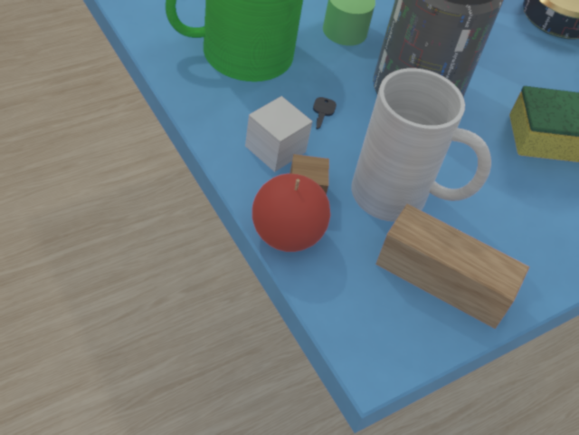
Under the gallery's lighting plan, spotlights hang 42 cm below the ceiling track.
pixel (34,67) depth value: 189 cm
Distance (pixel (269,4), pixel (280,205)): 20 cm
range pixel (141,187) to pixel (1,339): 45 cm
